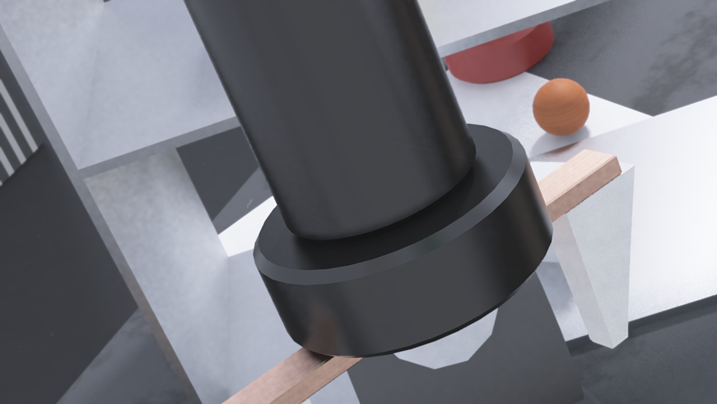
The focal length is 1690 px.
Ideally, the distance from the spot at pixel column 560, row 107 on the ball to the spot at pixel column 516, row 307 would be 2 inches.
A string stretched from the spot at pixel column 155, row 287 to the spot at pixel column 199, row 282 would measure 4 inches.
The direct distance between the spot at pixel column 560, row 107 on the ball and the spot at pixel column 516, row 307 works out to 15 inches.
